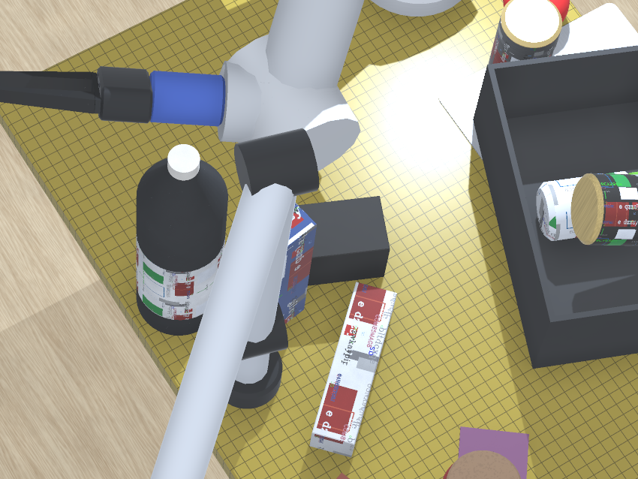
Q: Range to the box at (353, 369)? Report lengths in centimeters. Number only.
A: 248
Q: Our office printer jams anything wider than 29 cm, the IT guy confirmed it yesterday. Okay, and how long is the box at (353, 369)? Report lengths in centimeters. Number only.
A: 18
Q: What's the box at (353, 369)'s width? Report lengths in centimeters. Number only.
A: 4
